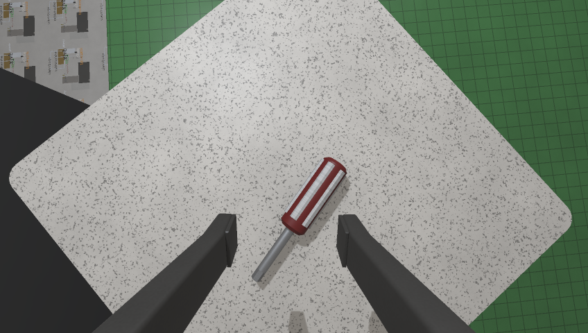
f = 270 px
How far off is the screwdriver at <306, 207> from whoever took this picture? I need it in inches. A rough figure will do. 9 in
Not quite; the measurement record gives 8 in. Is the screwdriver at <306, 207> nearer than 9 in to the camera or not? yes
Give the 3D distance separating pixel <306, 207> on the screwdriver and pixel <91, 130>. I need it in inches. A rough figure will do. 7 in
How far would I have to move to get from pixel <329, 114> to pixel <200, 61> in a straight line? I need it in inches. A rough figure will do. 5 in
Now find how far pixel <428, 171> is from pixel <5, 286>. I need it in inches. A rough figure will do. 23 in
